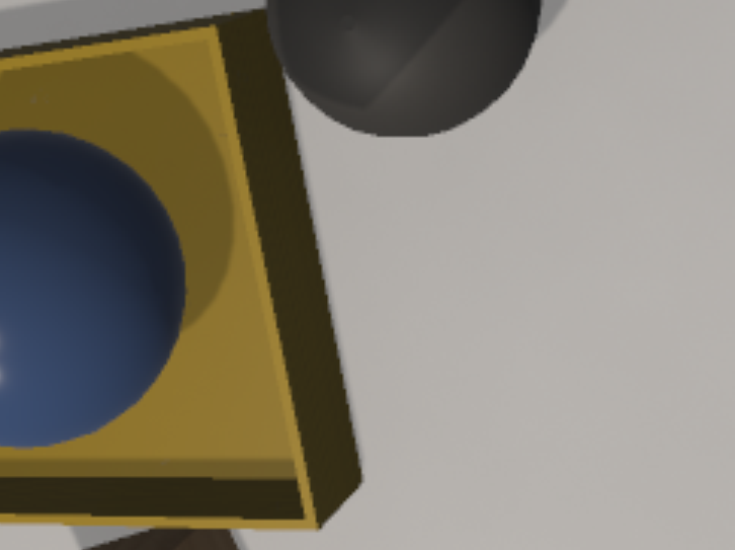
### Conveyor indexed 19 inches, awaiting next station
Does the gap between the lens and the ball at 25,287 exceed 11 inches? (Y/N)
N

